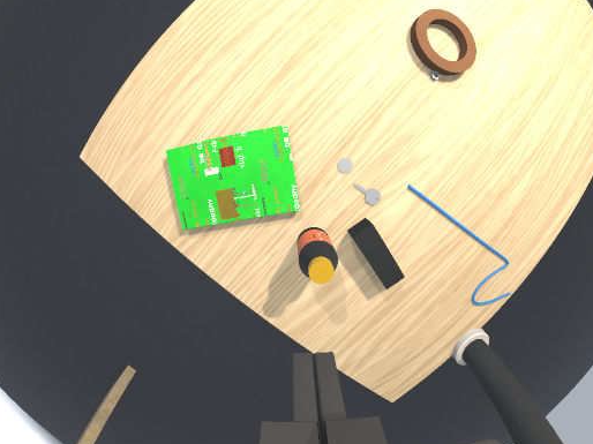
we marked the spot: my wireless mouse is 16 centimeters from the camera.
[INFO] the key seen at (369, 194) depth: 41.5 centimeters
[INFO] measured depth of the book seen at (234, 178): 38.9 centimeters
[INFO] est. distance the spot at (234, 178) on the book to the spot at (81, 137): 145.7 centimeters
